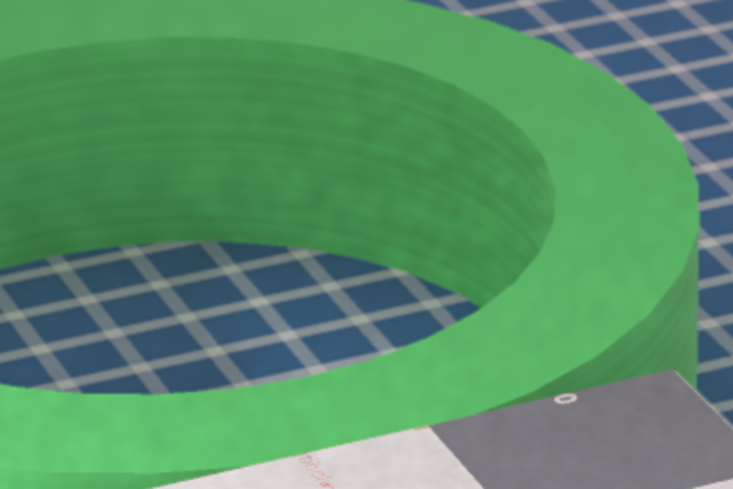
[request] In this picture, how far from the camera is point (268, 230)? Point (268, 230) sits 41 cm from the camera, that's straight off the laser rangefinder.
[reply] 41 cm
